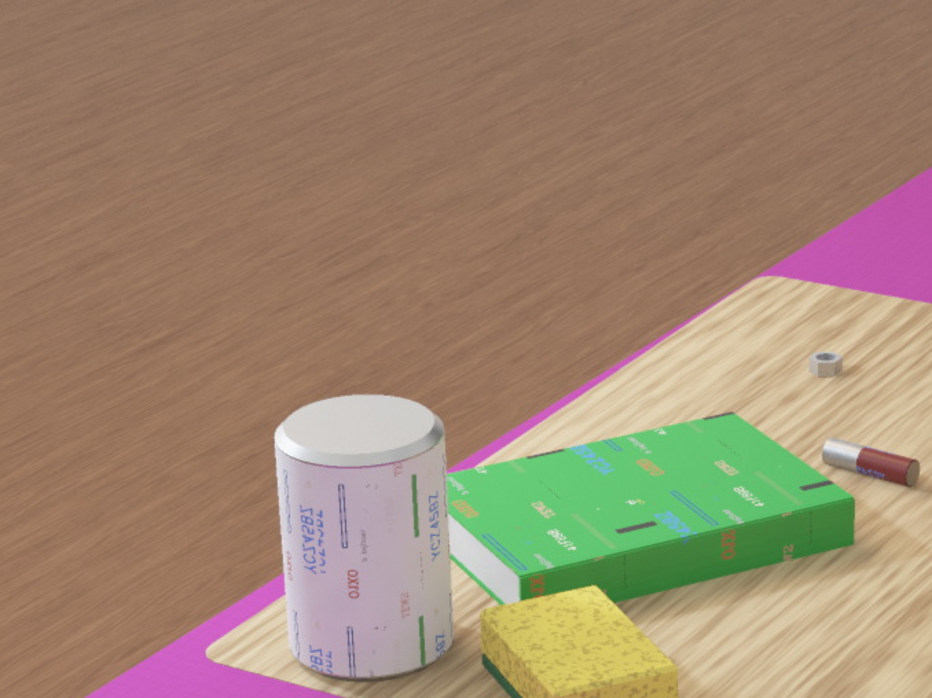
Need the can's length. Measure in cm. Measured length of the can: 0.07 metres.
7
